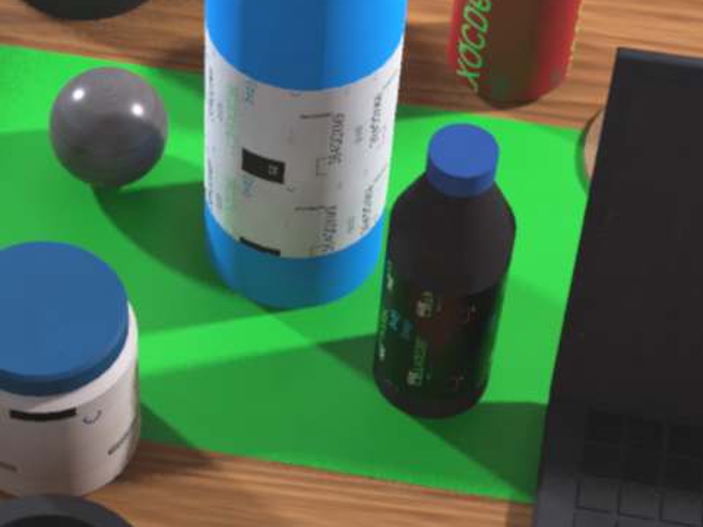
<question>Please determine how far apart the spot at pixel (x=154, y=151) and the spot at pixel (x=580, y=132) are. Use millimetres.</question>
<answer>227 mm</answer>
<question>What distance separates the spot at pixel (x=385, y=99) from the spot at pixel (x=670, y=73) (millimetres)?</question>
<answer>130 mm</answer>
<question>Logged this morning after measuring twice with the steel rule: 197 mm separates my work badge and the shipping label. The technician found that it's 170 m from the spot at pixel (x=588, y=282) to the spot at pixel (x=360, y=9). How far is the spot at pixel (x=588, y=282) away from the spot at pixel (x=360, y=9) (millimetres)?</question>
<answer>Roughly 170 mm. The 170 m figure must have the wrong number or unit.</answer>
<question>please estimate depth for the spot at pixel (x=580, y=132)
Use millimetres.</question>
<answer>1165 mm</answer>
